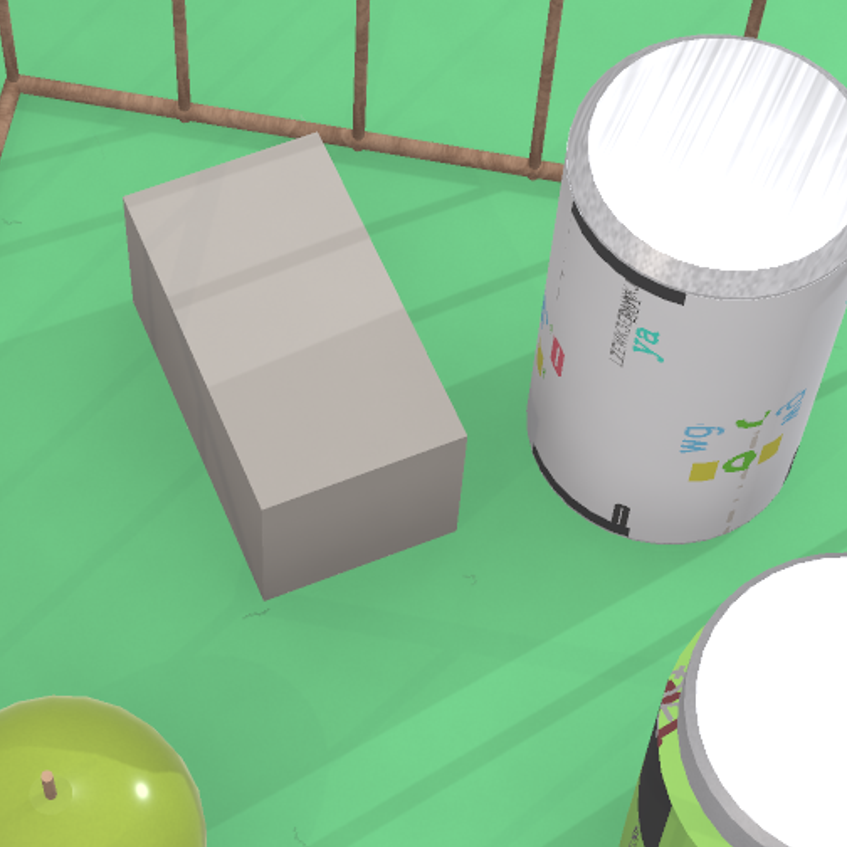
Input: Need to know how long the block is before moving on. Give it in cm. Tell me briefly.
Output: Estimated 10 cm.
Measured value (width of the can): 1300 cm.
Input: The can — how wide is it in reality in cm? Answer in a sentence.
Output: It looks closer to 6 cm, so I'd double-check that 1300 cm.
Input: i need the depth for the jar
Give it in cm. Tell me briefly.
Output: Depth: 52 cm.
